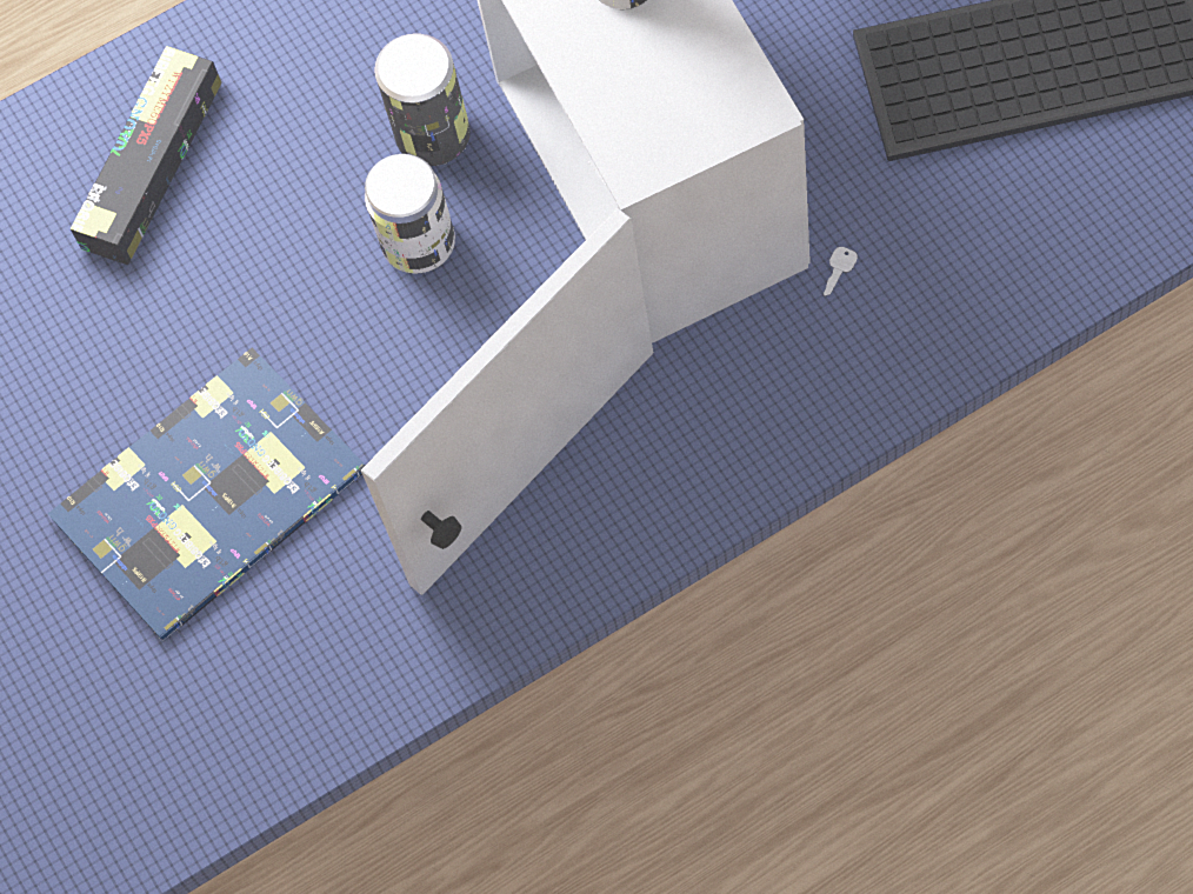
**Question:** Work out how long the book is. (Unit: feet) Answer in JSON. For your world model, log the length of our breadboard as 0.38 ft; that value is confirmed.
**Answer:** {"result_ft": 0.7}

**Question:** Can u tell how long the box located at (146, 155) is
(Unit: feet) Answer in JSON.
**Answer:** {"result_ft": 0.6}

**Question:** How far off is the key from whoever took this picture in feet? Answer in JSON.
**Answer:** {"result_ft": 8.3}

